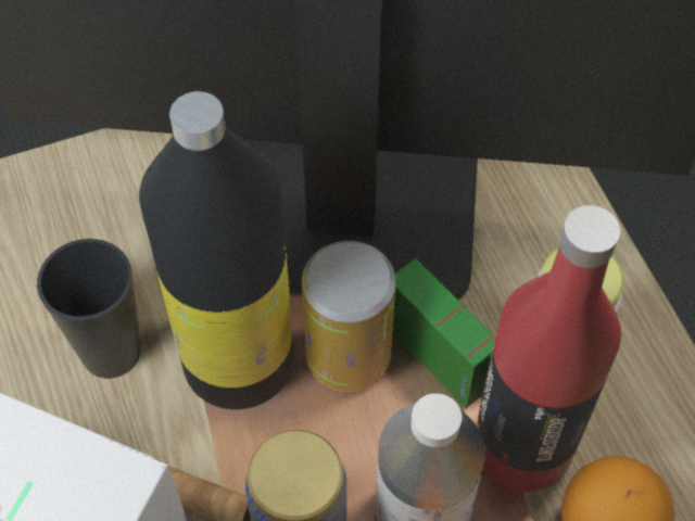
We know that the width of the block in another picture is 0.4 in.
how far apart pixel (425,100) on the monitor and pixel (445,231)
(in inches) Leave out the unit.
6
